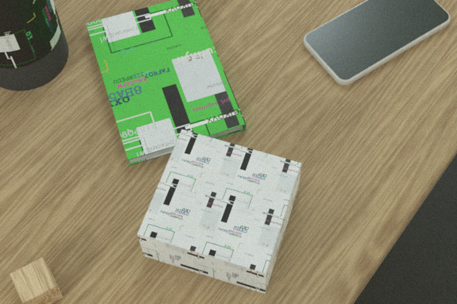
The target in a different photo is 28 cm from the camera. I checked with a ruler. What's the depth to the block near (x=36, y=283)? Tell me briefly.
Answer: Seen from the camera, the block near (x=36, y=283) lies at a depth of 63.7 cm.
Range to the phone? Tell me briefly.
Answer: The camera is separated from the phone by 80.5 cm.
